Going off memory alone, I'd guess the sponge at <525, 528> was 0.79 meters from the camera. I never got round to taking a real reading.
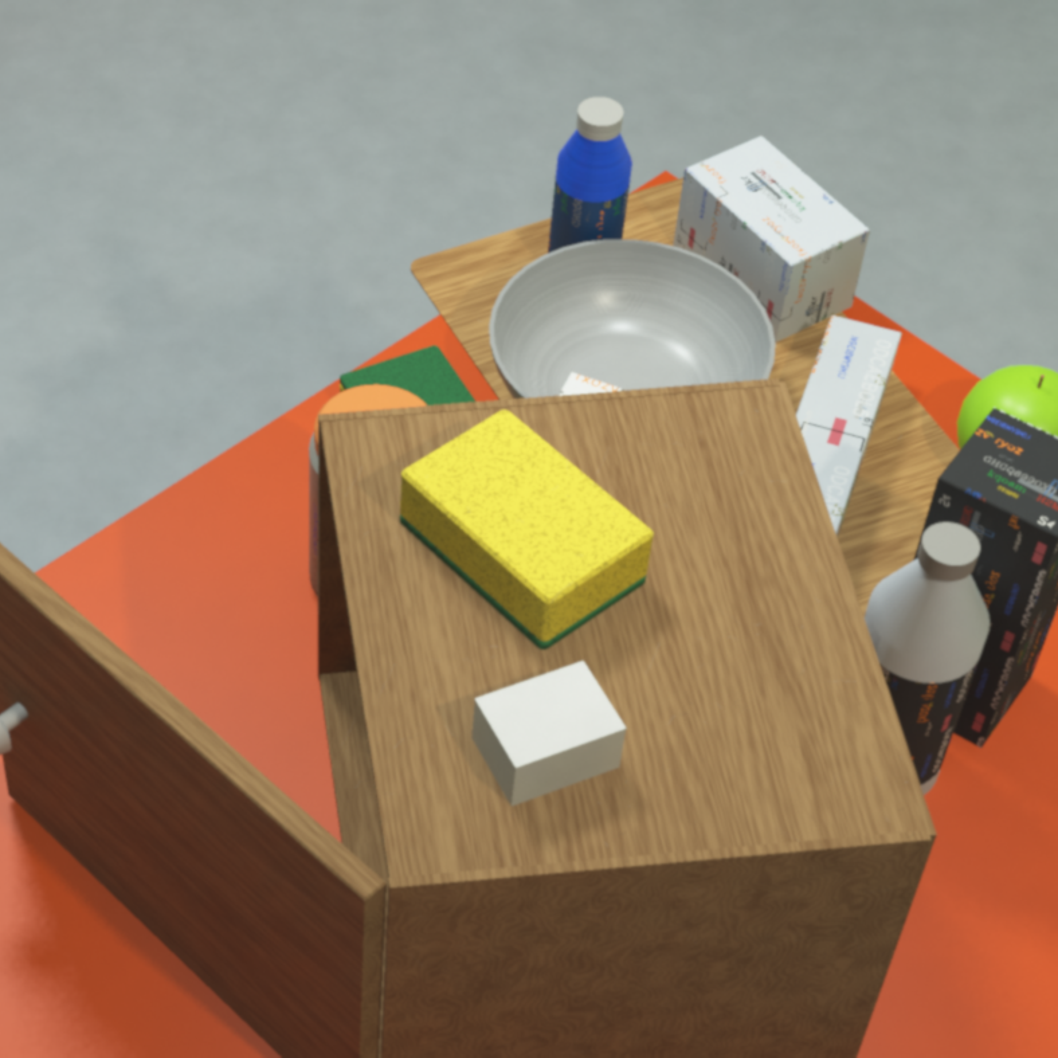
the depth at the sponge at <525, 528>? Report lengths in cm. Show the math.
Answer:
Actual size ≈ 11.8 cm
Edge pixels: (439, 448), (612, 605)
Size in pixels = √((612 - 439)² + (605 - 448)²) = 234 px
Focal length ≈ 2370 px
Distance from the camera = focal length × actual size / size in pixels = 2370 × 11.8 / 234 = 119.5 cm
